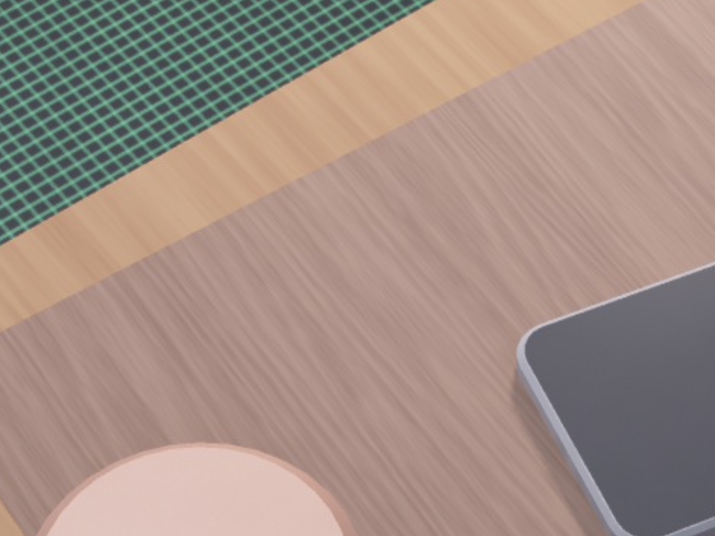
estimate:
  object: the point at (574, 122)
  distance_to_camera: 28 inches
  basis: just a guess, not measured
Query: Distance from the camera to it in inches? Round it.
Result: 32
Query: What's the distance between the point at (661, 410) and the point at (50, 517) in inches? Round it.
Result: 6
